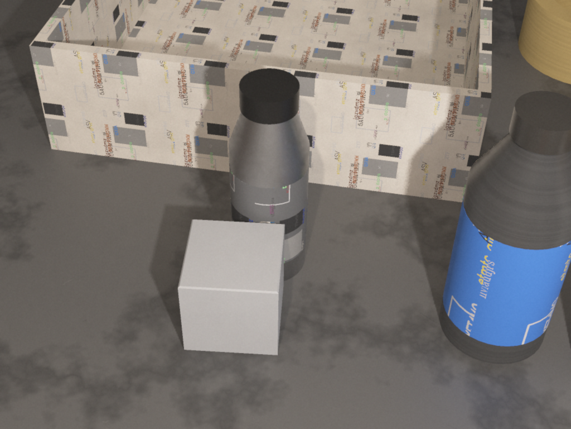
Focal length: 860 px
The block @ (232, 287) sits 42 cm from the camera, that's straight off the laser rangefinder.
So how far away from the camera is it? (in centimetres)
That's 42 cm.
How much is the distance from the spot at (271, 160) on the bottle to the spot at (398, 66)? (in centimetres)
Straight line: 25.5 cm.
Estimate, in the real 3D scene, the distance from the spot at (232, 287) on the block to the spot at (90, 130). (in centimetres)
It comes to 19.5 cm.
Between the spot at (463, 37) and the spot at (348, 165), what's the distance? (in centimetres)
Straight line: 20.9 cm.
